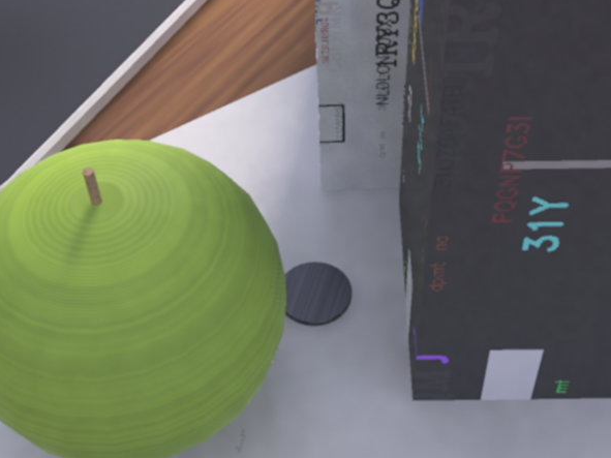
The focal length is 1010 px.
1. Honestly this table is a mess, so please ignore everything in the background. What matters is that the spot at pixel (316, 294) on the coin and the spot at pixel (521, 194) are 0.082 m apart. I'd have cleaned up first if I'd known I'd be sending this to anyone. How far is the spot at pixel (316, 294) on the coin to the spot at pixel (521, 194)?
0.082 m
